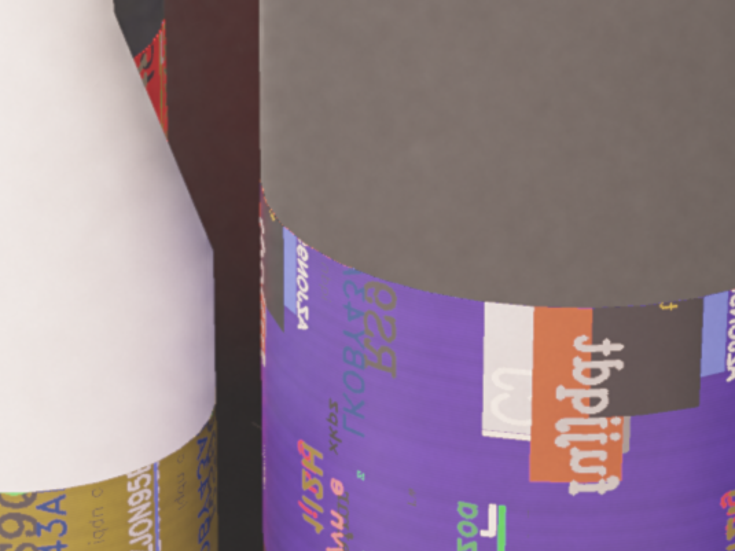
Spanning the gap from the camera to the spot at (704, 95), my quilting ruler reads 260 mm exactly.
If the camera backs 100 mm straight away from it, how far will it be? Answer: 360 mm.
